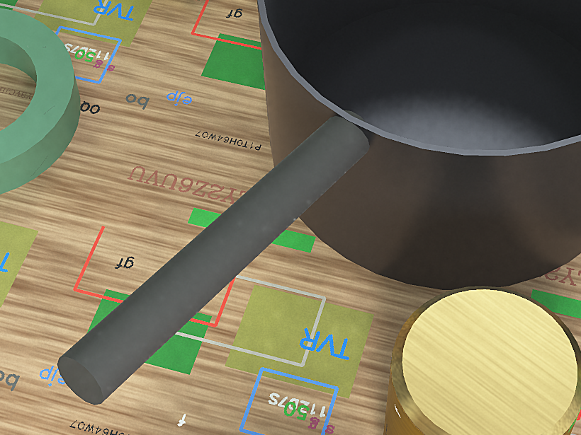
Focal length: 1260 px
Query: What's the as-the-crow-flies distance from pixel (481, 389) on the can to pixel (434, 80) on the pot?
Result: about 0.263 m
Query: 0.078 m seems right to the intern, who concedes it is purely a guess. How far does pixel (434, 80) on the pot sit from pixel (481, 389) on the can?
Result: about 0.263 m
